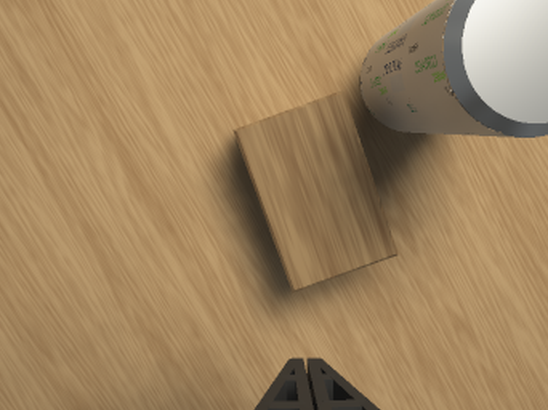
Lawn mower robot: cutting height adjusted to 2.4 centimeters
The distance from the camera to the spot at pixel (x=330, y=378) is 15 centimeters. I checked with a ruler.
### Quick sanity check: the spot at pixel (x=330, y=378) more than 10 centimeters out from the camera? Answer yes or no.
yes

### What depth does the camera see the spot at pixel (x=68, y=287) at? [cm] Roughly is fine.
30 centimeters

